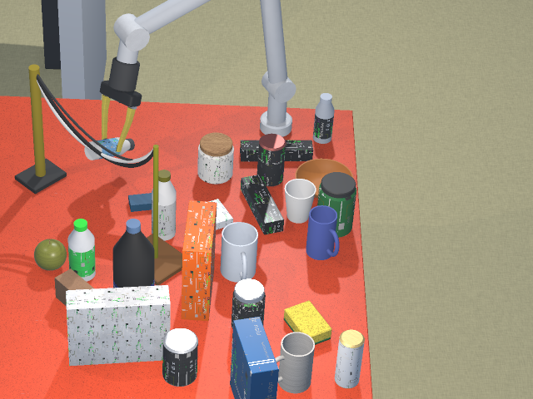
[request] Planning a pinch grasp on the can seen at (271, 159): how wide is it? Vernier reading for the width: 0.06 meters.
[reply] 0.06 meters
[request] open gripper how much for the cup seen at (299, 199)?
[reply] roughly 0.06 meters
